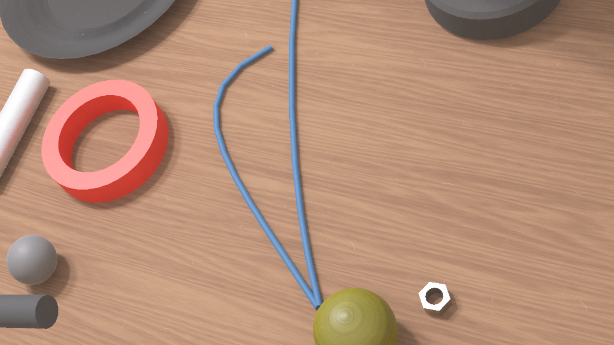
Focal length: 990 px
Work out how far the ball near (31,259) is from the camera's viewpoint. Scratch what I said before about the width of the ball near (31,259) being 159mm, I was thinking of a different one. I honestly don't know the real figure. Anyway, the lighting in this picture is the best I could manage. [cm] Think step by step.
True size ≈ 3.9 cm
Opposite edges: (6, 259), (57, 259)
Size in pixels = 57 - 6 = 51 px
Depth = focal length * true size / size in pixels = 990 * 3.9 / 51 = 75.7 cm
